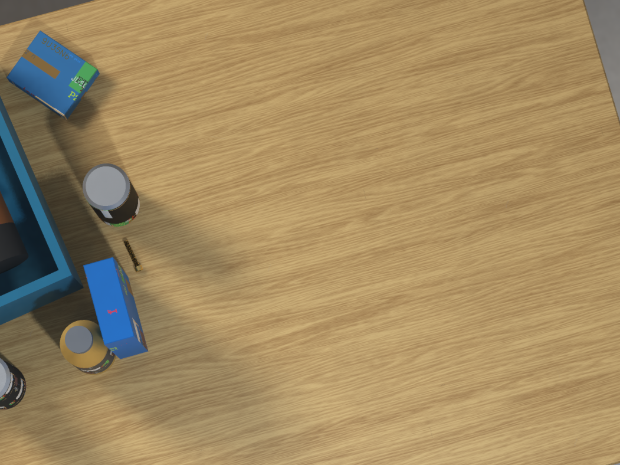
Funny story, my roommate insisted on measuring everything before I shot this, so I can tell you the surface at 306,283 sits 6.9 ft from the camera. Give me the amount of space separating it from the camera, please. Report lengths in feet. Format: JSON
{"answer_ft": 6.9}

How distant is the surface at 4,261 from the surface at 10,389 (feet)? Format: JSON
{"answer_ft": 0.4}

